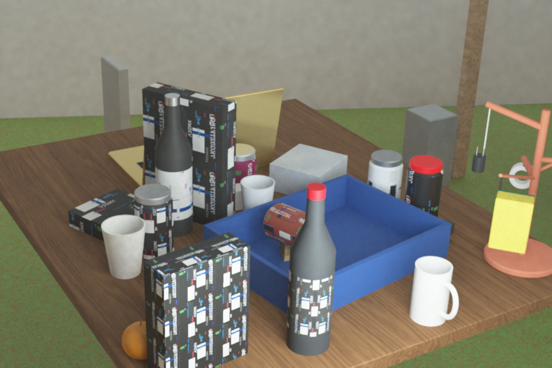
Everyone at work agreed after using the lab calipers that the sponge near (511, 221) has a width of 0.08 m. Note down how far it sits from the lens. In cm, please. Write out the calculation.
Real size ≈ 8.0 cm (from the question)
Opposite edges: (493, 218), (529, 224)
Size in the image = √((529 - 493)² + (224 - 218)²) = 36 px
Focal length ≈ 900 px
Distance = focal length · real size / size in the image = 900 · 8.0 / 36 = 200.0 cm
